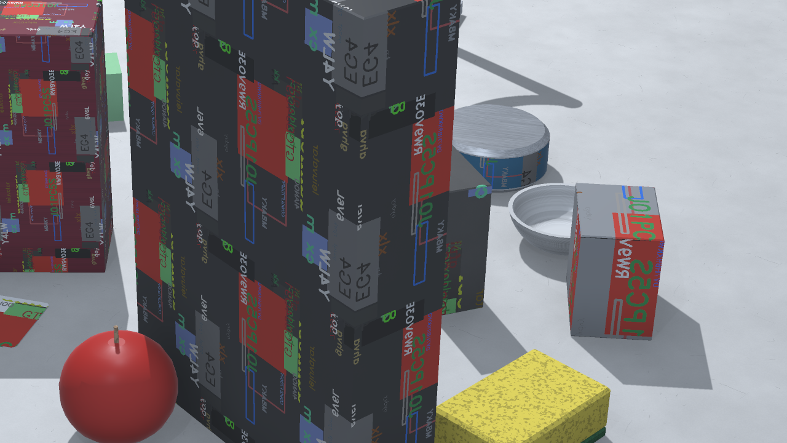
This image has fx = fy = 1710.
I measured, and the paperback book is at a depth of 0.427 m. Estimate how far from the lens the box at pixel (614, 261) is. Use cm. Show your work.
Actual span ≈ 9.9 cm
Edge pixels: (607, 337), (622, 185)
Apparent span = √((622 − 607)² + (337 − 185)²) = 153 px
Distance from the camera = focal length × actual span / apparent span = 1710 × 9.9 / 153 = 110.6 cm
